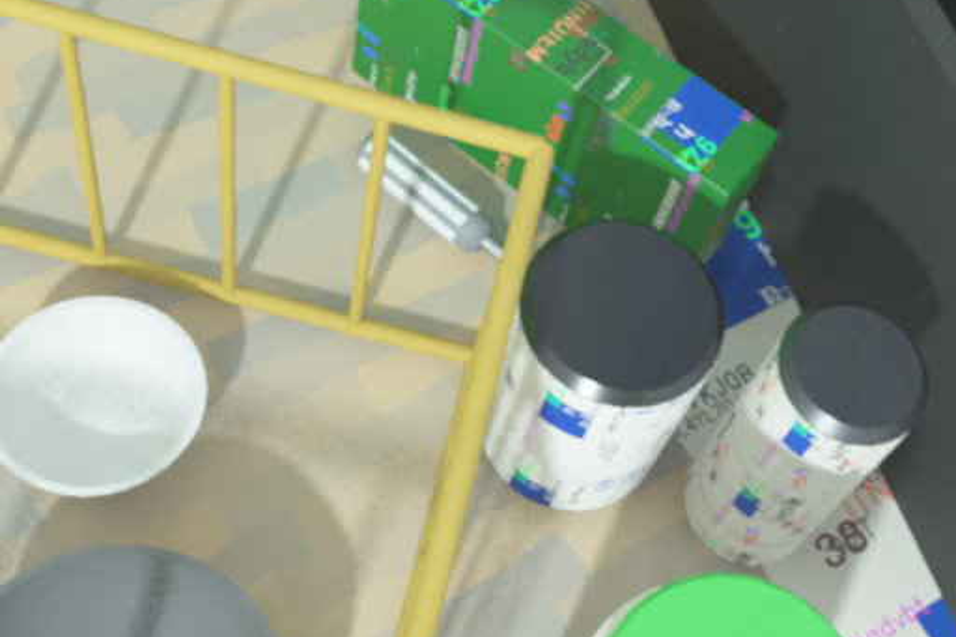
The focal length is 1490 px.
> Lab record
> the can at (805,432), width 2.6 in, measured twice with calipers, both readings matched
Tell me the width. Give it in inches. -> 2.6
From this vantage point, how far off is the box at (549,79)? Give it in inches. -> 30.3
